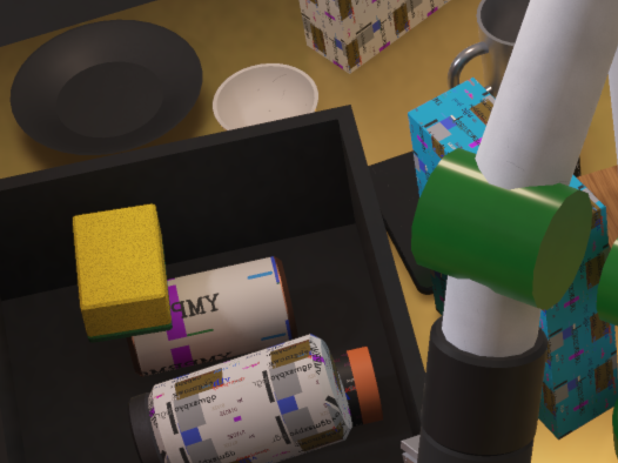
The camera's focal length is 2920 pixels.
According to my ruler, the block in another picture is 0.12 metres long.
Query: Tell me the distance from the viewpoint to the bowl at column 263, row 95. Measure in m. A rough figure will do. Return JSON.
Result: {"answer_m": 2.4}
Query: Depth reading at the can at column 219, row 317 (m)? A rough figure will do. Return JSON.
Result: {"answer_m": 2.1}
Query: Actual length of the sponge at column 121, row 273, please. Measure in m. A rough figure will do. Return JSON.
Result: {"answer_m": 0.1}
